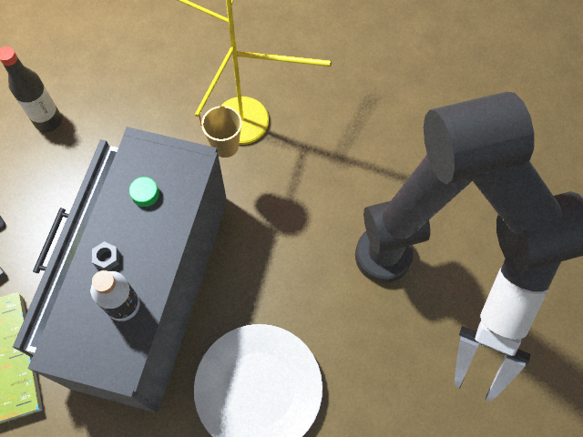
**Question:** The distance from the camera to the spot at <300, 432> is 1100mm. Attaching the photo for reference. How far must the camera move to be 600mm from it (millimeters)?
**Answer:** 500

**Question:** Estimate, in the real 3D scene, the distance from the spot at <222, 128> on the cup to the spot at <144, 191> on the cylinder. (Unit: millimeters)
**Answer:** 191

